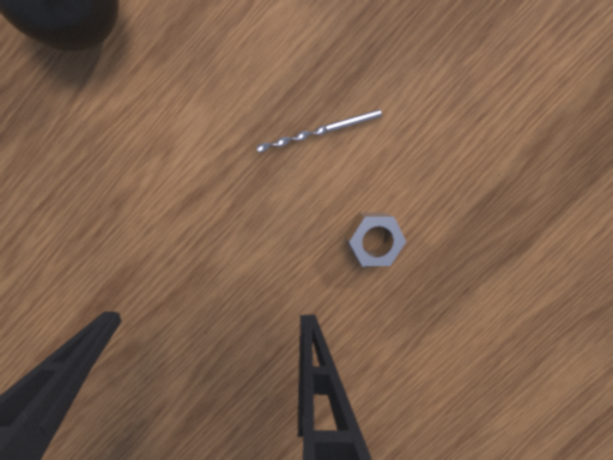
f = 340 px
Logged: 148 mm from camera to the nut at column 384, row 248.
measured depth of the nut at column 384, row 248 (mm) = 148
